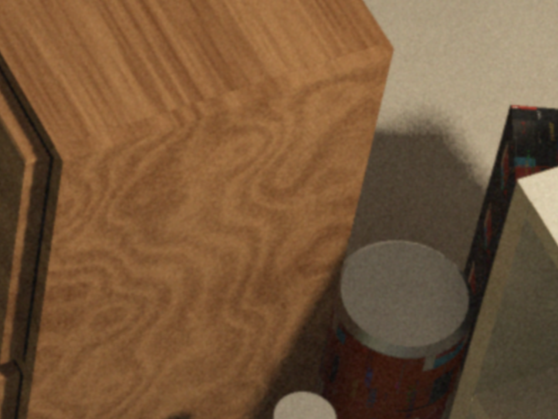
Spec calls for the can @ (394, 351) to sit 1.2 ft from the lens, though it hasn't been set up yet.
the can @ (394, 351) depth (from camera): 6.7 ft.
